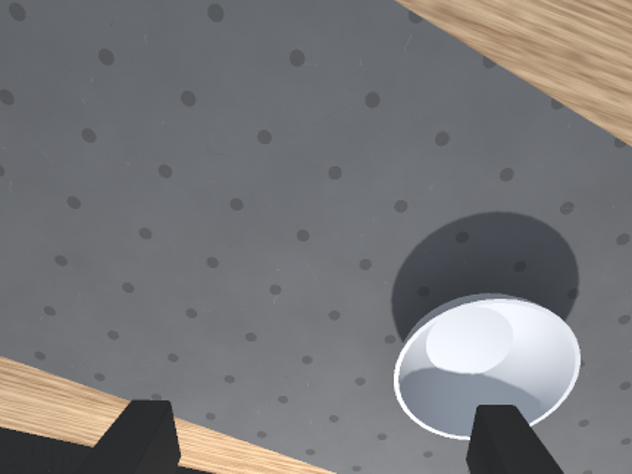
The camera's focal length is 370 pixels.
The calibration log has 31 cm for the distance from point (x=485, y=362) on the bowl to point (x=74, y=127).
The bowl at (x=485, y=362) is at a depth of 27 cm.
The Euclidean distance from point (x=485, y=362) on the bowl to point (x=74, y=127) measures 31 cm.
